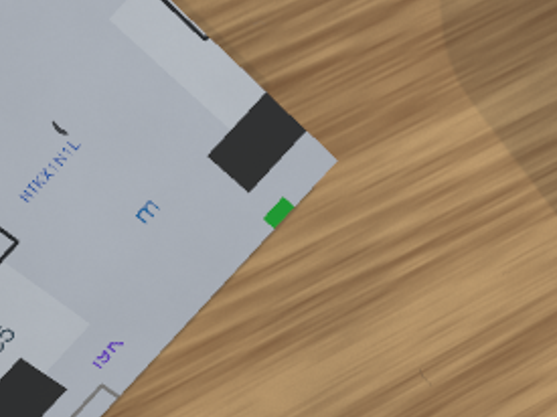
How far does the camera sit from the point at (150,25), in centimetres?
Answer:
About 20.5 cm.
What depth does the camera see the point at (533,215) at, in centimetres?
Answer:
About 25.2 cm.
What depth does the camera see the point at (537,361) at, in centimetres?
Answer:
About 26.5 cm.
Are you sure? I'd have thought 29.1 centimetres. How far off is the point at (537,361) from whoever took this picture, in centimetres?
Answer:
About 26.5 cm.
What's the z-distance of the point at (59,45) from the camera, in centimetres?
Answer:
About 20.2 cm.
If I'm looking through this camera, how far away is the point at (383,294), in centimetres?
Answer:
About 24.9 cm.
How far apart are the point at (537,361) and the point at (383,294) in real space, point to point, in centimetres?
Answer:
About 6.4 cm.
